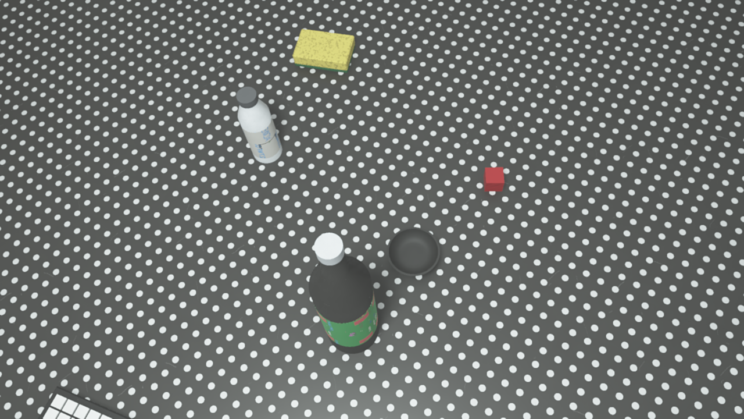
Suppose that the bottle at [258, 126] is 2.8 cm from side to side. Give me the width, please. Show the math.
Actual size = 2.8 cm (your figure)
Answer: 2.8 cm
